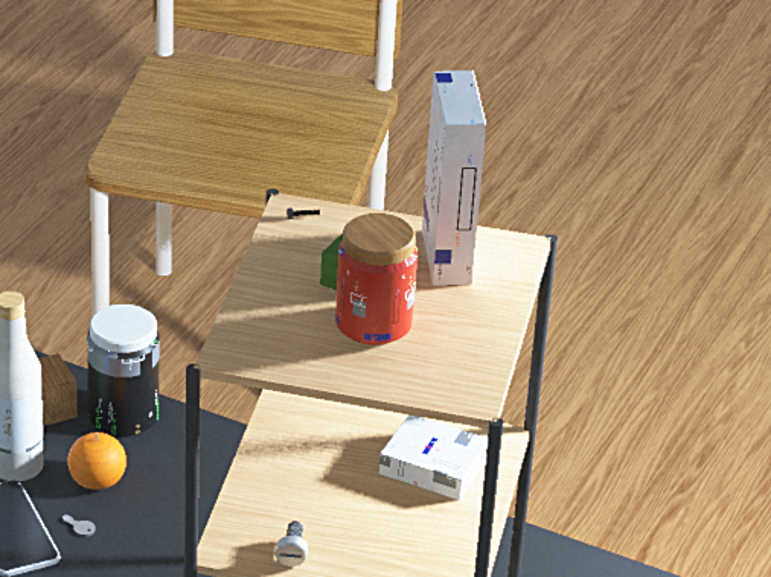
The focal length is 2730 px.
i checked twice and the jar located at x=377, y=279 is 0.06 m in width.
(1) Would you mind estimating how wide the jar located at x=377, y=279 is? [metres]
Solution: 0.06 m
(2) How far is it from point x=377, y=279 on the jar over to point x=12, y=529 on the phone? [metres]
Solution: 0.62 m
